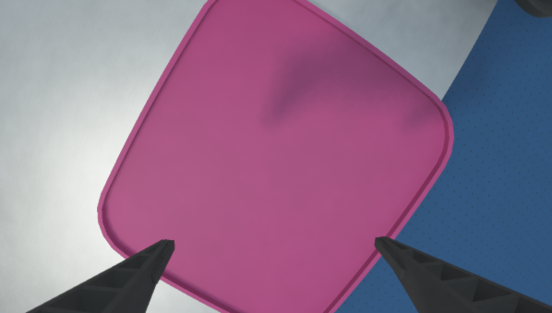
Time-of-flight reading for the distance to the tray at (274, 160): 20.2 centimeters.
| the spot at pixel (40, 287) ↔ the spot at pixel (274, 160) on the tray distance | 20.8 centimeters |
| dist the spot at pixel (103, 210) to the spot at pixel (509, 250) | 29.5 centimeters |
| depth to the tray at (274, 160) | 20.2 centimeters |
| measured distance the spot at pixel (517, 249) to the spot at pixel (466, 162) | 9.6 centimeters |
